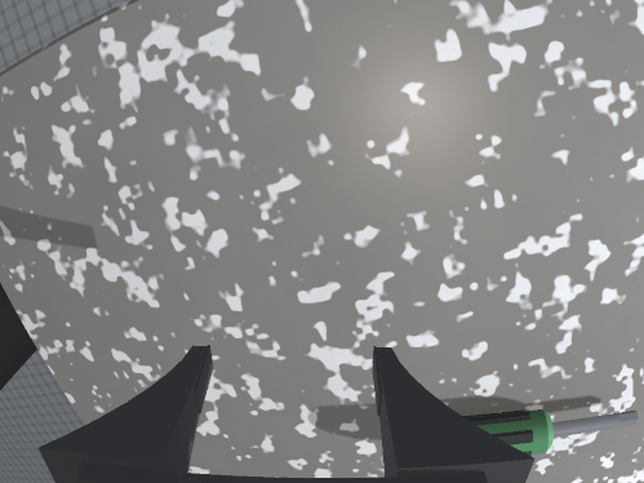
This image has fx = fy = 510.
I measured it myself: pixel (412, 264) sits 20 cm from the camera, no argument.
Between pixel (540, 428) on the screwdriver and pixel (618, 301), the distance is 6.6 cm.
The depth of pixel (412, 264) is 20 cm.
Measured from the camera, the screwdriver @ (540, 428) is 20.5 cm away.
